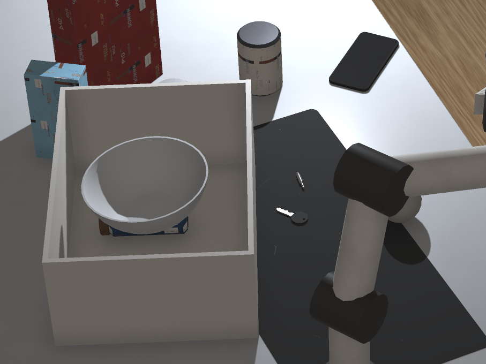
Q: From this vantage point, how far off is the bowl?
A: approx. 2.93 meters
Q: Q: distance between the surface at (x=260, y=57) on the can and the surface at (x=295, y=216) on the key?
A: approx. 0.32 meters
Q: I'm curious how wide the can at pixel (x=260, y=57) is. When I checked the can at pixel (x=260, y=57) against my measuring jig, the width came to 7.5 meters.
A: About 0.07 meters, going by the photo. Is 7.5 meters a typo?
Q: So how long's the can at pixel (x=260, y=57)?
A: approx. 0.13 meters
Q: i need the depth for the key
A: approx. 2.97 meters
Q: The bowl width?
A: approx. 0.19 meters
